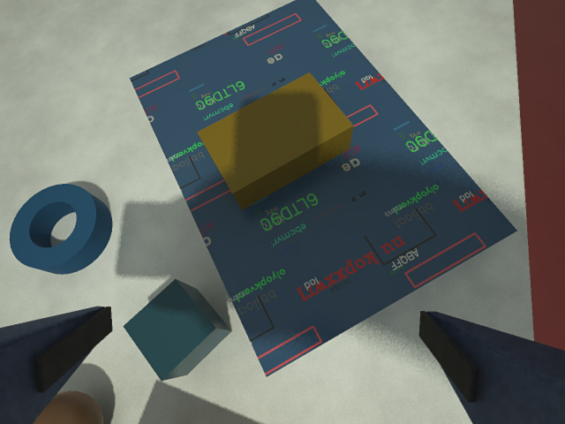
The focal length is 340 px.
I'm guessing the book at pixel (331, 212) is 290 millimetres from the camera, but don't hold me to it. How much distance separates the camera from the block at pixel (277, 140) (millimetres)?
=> 183 millimetres
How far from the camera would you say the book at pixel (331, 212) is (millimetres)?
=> 189 millimetres
